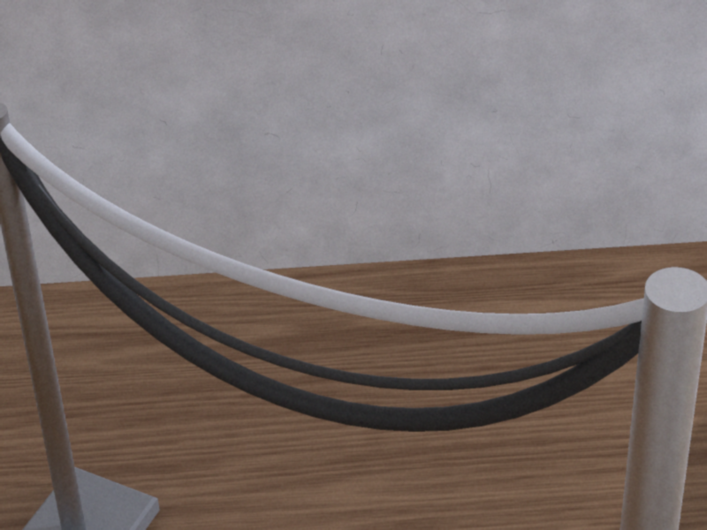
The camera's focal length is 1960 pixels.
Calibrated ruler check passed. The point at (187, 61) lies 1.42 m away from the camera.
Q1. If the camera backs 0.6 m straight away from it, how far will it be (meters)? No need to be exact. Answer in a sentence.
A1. That comes to 2.02 m.

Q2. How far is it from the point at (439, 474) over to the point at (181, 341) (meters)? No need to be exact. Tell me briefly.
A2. 0.27 m

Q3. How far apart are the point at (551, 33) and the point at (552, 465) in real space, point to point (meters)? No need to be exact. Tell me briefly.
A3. 0.37 m

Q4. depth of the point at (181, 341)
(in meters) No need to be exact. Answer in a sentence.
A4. The camera is 0.98 m from the point at (181, 341).

